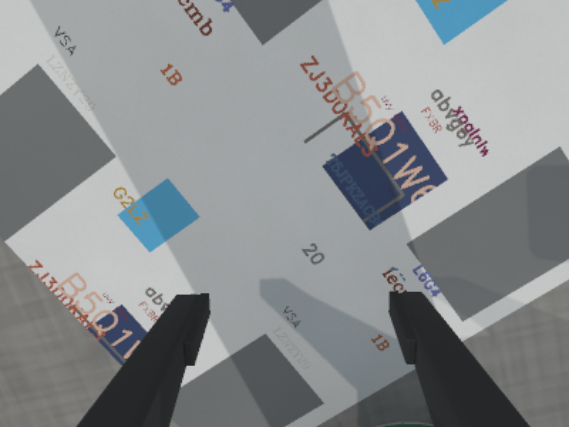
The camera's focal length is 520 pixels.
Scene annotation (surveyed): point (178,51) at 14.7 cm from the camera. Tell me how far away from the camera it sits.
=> 14.7 cm.
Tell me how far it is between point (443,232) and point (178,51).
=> 9.7 cm.
